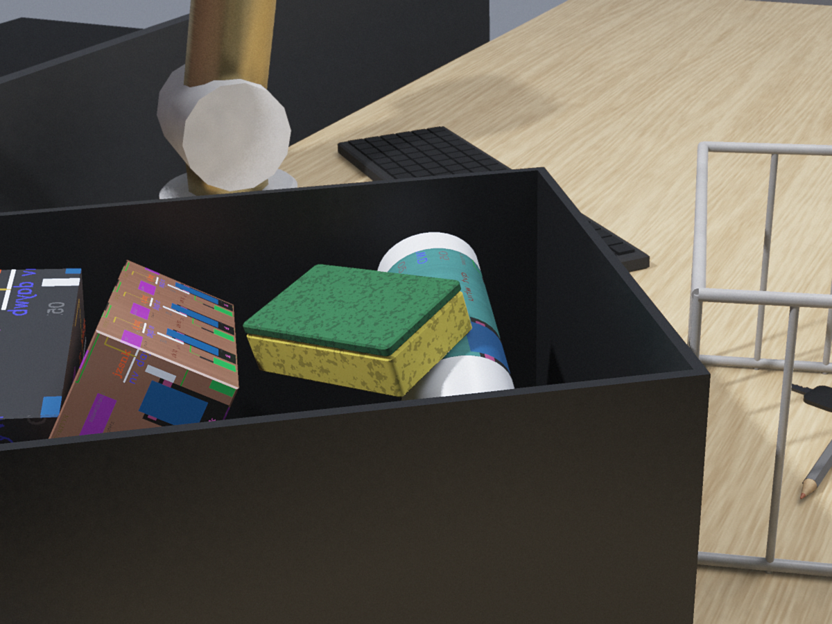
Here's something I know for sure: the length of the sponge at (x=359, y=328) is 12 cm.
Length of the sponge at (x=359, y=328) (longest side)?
12 cm

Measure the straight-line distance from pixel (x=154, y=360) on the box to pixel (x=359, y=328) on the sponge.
about 13 cm

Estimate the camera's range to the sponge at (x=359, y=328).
about 69.4 cm

